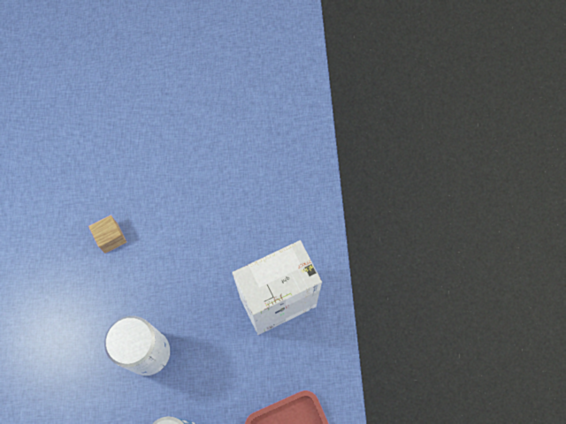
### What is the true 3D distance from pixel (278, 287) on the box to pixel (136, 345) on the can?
roughly 198 mm

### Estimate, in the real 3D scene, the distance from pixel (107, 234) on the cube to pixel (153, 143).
roughly 182 mm

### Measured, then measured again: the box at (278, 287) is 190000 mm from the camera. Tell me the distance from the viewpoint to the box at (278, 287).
That 190000 mm doesn't fit this picture. I'd estimate 798 mm.

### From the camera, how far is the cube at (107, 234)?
roughly 952 mm

